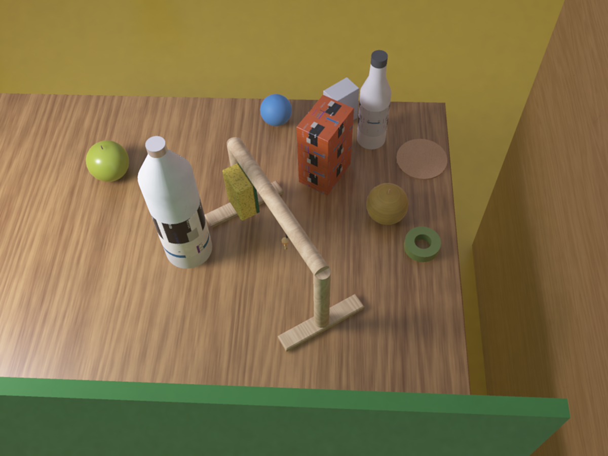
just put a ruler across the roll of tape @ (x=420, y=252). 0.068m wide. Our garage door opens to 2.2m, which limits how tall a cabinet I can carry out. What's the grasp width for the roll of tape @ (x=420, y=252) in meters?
0.068m

